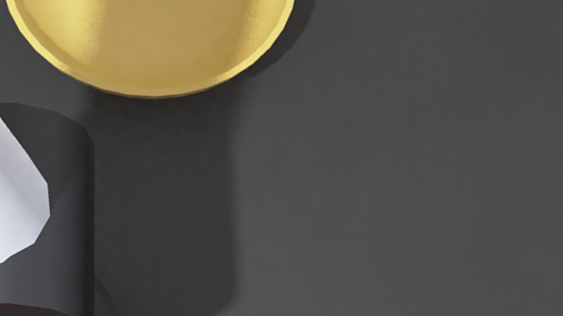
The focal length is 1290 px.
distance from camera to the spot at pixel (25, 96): 21.8in
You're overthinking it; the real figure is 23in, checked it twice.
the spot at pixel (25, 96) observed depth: 23in
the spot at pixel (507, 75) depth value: 24.3in
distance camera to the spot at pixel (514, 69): 24.4in
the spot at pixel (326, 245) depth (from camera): 22.4in
